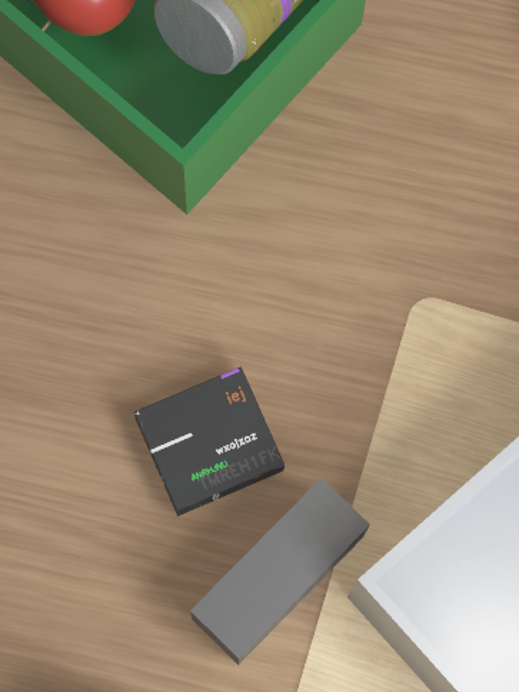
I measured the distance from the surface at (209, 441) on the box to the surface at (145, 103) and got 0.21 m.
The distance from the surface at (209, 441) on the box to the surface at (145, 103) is 0.21 m.
